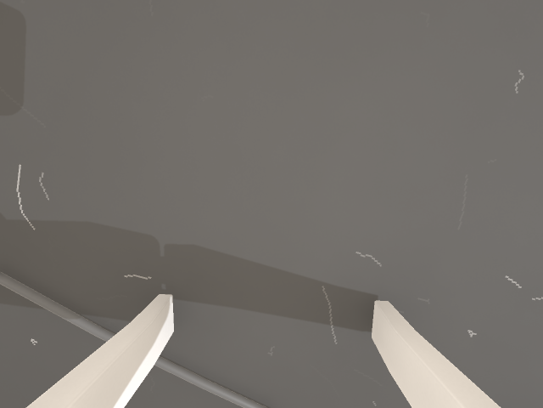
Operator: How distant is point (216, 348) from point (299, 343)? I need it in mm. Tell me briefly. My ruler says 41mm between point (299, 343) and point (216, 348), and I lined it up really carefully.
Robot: As the crow flies, point (299, 343) to point (216, 348) is 41mm.
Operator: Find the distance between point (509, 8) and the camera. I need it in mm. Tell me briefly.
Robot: The range from the camera to point (509, 8) is 112mm.
